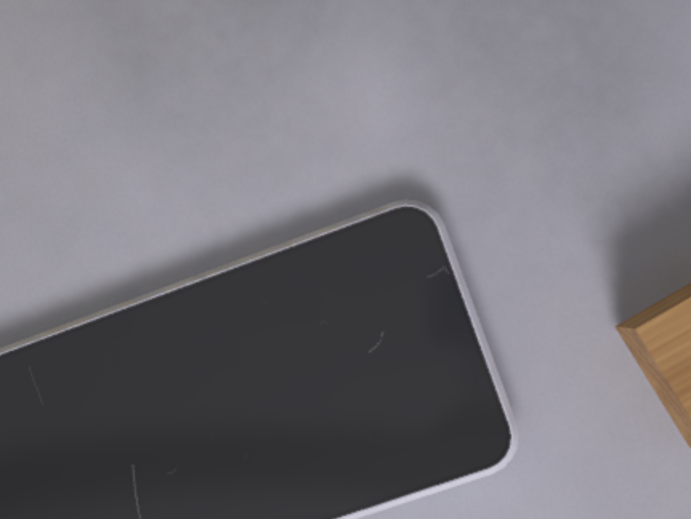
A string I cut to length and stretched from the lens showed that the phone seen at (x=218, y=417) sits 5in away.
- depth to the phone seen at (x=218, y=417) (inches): 5
